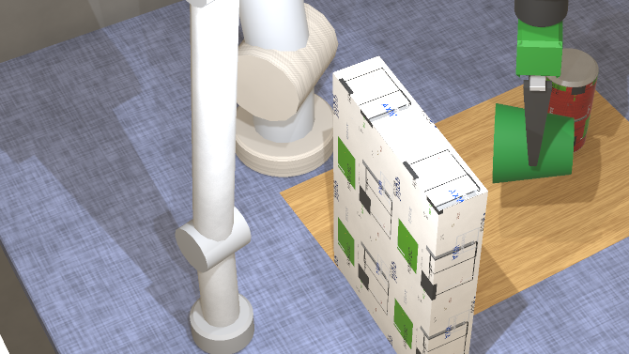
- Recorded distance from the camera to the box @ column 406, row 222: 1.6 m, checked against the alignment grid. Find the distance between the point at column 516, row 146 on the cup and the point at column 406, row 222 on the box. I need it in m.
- 0.26 m
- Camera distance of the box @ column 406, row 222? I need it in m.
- 1.6 m
